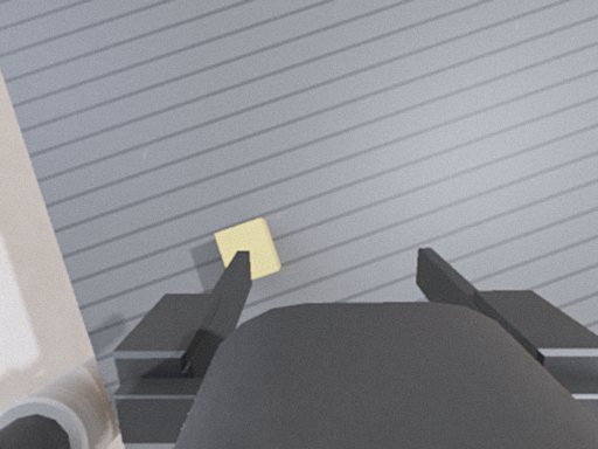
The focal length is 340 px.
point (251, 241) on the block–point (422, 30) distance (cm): 26.4
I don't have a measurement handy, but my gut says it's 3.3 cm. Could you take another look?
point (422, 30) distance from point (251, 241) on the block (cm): 26.4
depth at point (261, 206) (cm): 32.4
